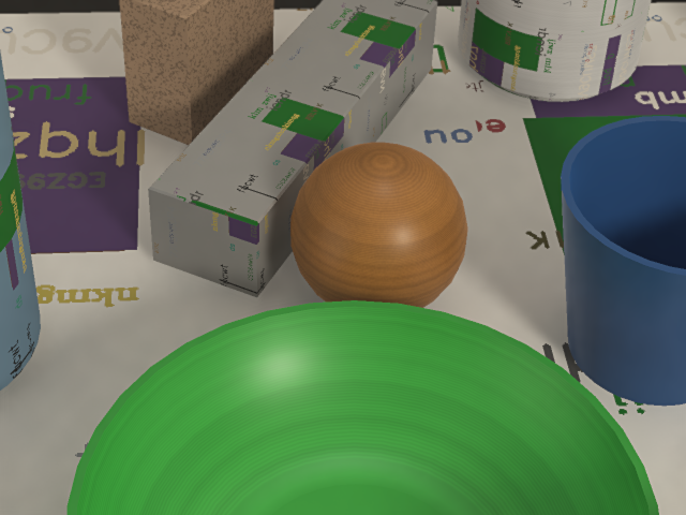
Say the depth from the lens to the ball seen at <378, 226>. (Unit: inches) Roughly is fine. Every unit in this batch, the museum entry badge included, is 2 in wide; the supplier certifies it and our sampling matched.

20

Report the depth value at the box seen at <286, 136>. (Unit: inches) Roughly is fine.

22

